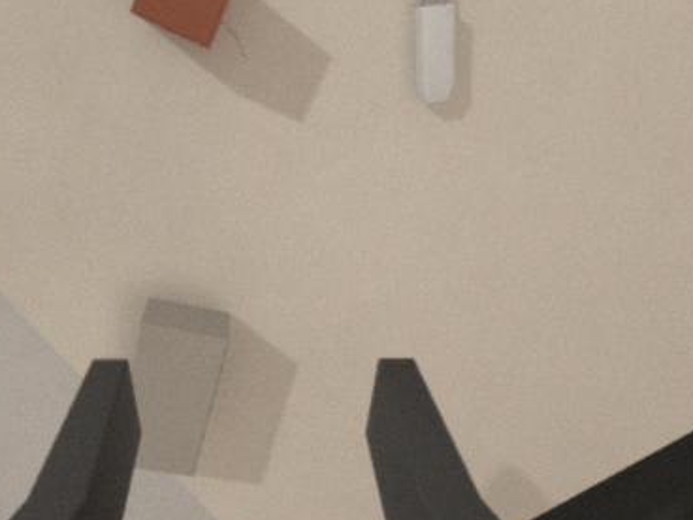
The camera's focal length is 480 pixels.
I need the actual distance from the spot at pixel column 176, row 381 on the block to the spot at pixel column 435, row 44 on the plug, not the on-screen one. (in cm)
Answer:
15.2
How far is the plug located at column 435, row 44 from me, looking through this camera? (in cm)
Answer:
16.7
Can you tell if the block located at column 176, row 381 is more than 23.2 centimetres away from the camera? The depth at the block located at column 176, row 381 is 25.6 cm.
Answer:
Yes.
